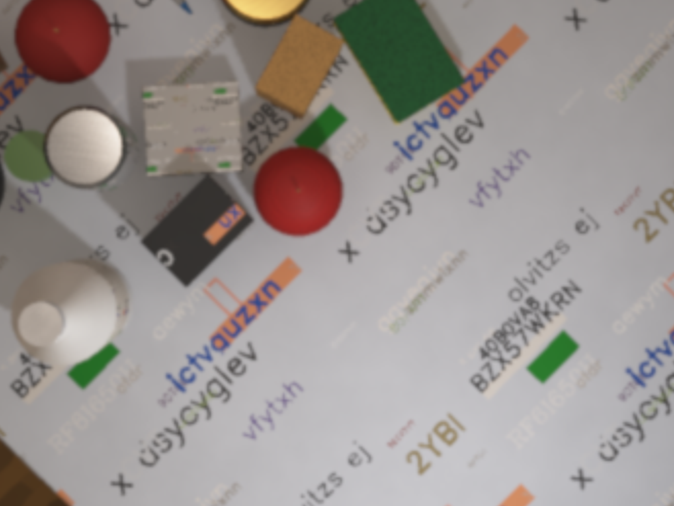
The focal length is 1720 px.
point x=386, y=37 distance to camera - 1.4 m
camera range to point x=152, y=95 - 1.4 m
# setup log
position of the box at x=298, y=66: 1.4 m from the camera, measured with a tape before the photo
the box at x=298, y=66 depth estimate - 1.4 m
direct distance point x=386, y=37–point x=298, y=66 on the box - 0.1 m
